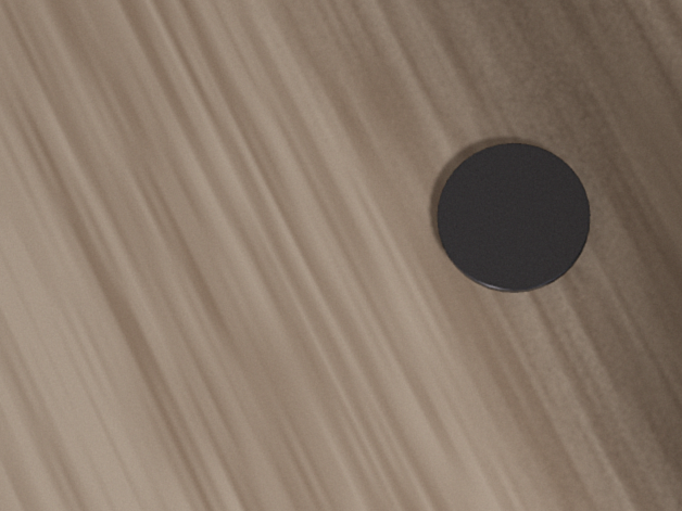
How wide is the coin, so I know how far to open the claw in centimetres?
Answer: 2.5 cm
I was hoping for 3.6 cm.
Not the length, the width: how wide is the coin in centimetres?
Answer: 2.5 cm
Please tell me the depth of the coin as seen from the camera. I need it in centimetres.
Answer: 37.4 cm
